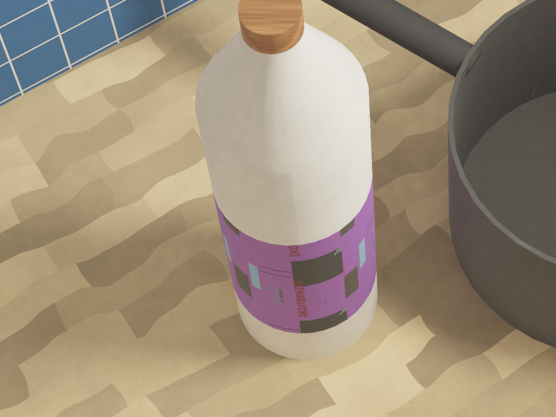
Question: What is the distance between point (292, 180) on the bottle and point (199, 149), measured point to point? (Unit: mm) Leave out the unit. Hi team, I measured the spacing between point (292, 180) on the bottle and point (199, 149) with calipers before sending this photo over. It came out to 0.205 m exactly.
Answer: 205

